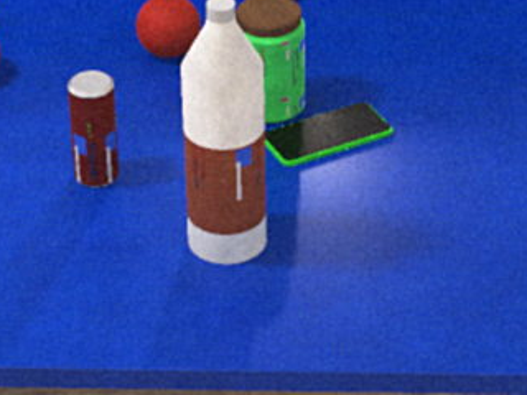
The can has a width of 0.05 m.
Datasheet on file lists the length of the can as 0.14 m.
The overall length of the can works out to 0.14 m.
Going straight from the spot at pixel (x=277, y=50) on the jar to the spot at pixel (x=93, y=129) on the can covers 0.25 m.
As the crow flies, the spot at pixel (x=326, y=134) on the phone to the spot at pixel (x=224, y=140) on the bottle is 0.31 m.
